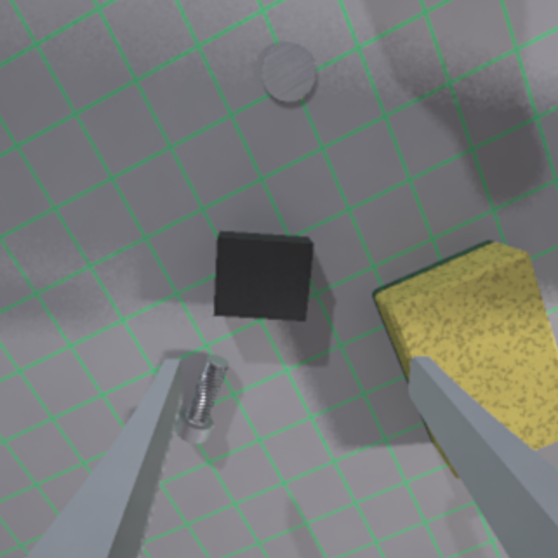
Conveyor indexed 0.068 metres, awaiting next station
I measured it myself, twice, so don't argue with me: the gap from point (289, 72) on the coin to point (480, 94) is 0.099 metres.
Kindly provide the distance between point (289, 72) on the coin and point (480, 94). 0.099 metres
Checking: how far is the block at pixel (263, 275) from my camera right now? 0.234 metres
